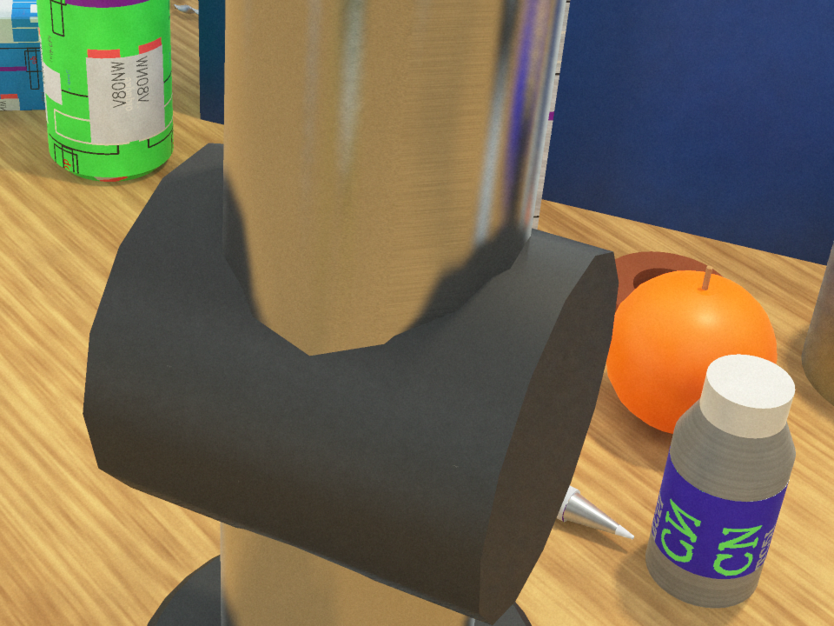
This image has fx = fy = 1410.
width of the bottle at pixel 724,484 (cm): 4.2
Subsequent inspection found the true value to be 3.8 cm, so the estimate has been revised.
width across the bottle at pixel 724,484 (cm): 3.8
